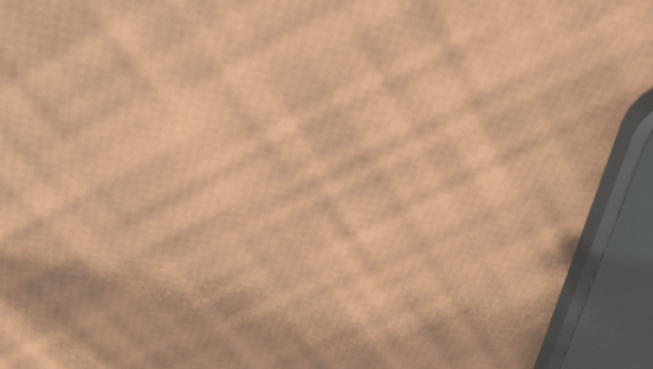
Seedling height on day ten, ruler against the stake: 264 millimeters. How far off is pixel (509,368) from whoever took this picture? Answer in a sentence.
It's 207 millimeters away.

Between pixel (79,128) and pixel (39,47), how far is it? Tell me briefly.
Around 17 millimeters, point to point.

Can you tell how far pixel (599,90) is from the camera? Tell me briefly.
Close to 163 millimeters.

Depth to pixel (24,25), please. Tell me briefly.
142 millimeters.

